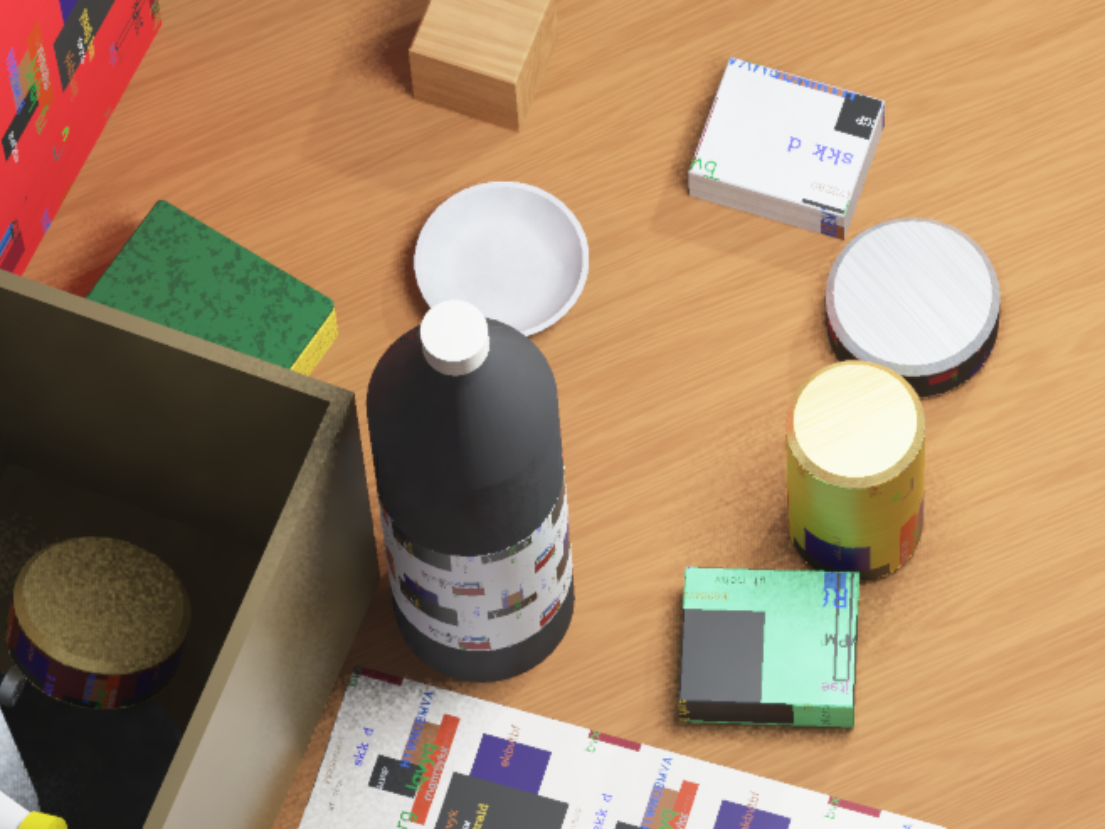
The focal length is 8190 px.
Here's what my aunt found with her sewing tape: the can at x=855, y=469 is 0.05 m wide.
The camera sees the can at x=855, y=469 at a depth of 3 m.
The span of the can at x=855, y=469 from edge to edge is 0.05 m.
